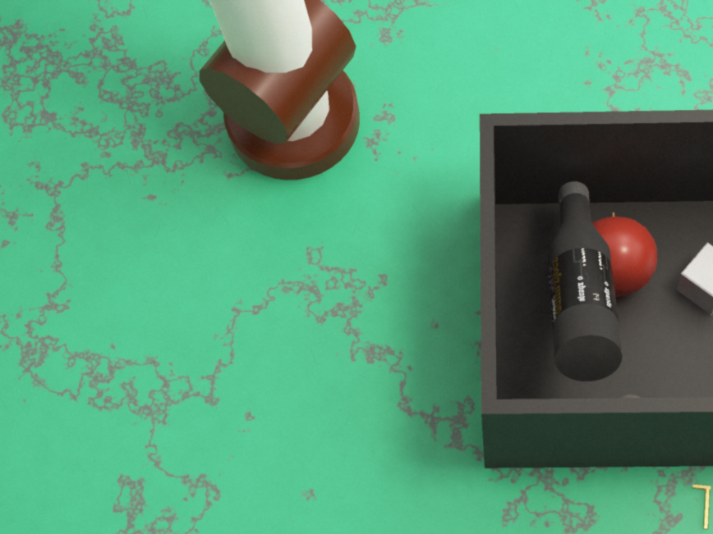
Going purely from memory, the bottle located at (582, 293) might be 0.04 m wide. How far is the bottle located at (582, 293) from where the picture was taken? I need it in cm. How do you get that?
Actual size ≈ 5.8 cm
Opposite edges: (550, 283), (613, 279)
Size in pixels = √((613 − 550)² + (283 − 279)²) = 63 px
Focal length ≈ 1470 px
Distance from the camera = focal length × actual size / size in pixels = 1470 × 5.8 / 63 = 135.3 cm
